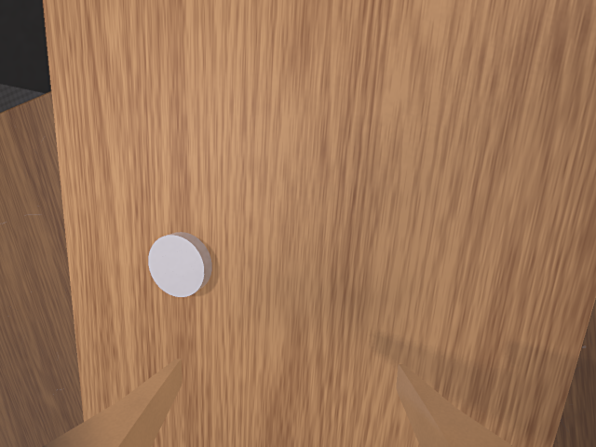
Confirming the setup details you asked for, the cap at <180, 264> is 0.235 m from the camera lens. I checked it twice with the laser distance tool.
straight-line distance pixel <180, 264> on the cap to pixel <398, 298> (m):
0.164
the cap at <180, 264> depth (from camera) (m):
0.235
